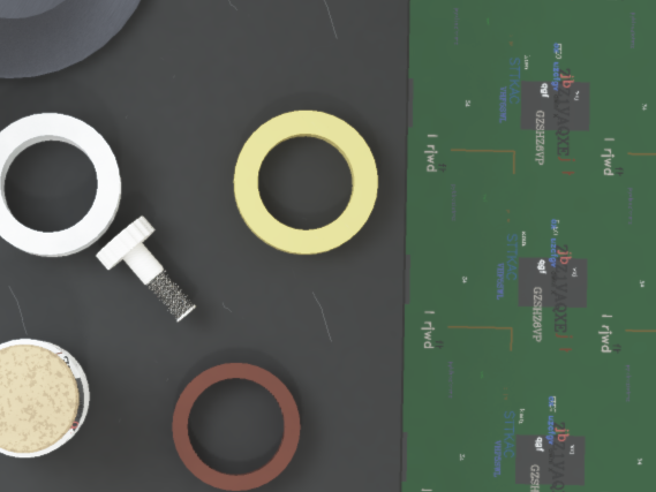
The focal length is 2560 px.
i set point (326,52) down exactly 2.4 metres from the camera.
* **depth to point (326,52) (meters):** 2.4
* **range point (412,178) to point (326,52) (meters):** 1.1
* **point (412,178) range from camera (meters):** 3.5
